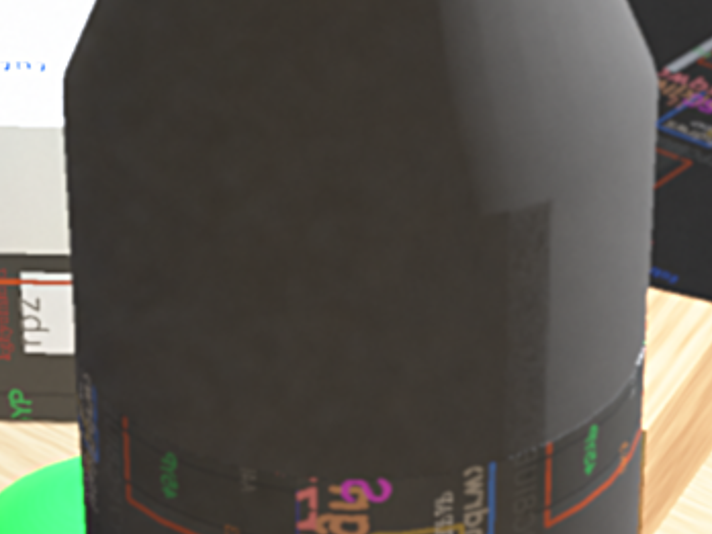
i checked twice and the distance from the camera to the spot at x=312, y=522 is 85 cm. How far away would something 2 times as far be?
170 cm

